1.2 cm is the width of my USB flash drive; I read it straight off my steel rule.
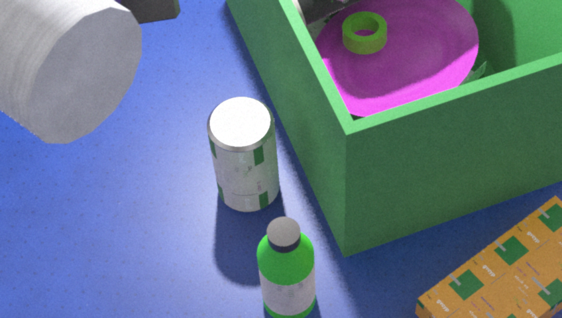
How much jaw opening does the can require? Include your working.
Depth ≈ 98.9 cm
Opposite edges: (212, 157), (276, 151)
Size in pixels = √((276 − 212)² + (157 − 151)²) = 64 px
Focal length ≈ 1000 px
True size = depth × size in pixels ÷ focal length = 98.9 × 64 ÷ 1000 = 6.3 cm
